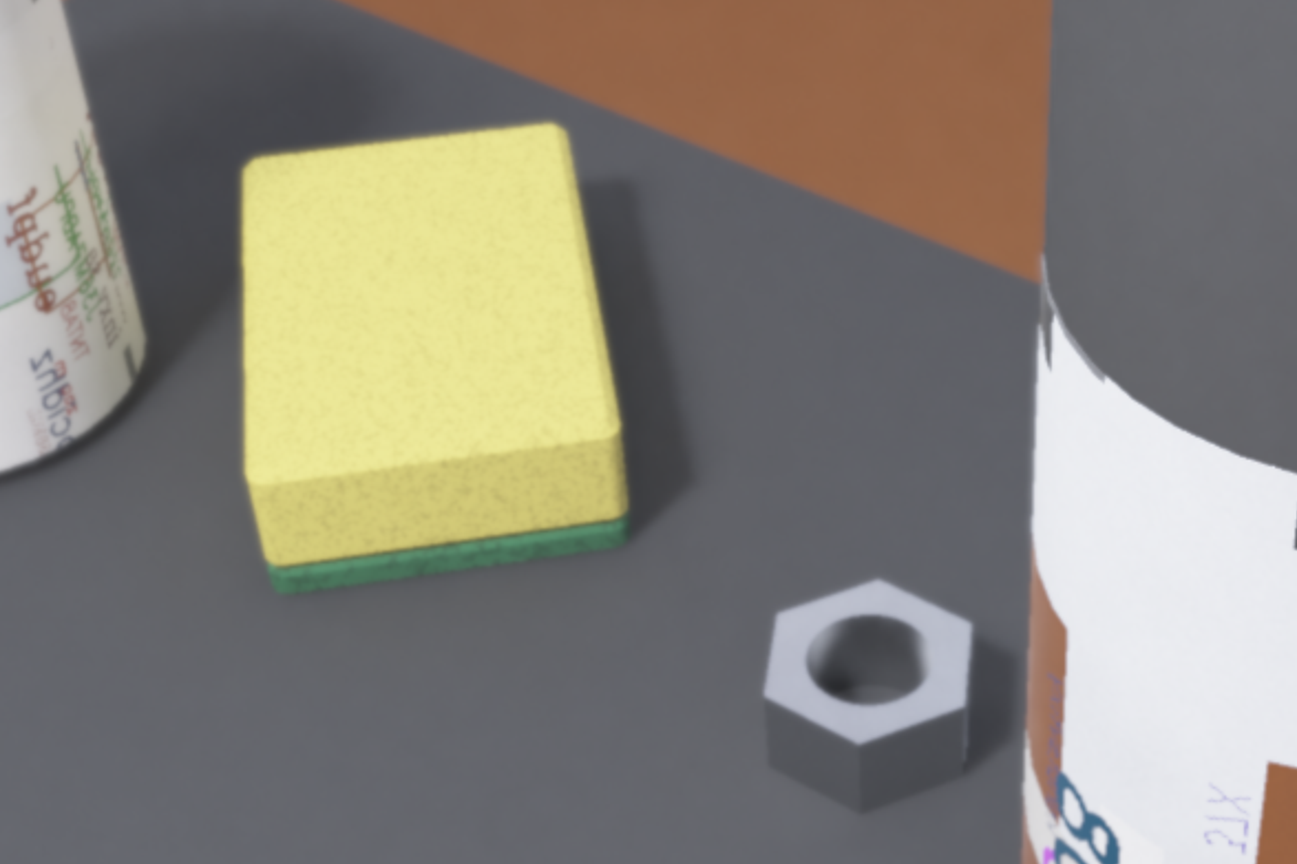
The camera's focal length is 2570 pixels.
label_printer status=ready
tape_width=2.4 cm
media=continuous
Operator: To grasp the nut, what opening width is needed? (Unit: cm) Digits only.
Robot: 3.2
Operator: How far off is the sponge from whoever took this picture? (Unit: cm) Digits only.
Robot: 45.8
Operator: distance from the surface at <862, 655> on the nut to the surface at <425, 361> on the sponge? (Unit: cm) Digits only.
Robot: 9.6
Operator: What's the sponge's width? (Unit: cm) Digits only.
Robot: 6.3
